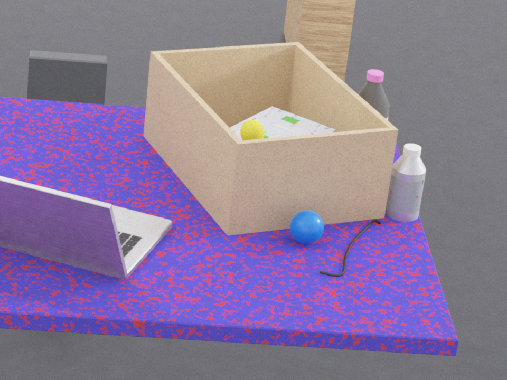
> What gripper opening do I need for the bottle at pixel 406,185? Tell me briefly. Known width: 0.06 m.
0.06 m wide.
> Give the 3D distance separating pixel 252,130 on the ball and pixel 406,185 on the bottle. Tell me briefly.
Straight line: 0.3 m.
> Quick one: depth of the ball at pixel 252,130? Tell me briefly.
The camera is 3.06 m from the ball at pixel 252,130.
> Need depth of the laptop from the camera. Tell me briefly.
That's 2.74 m.
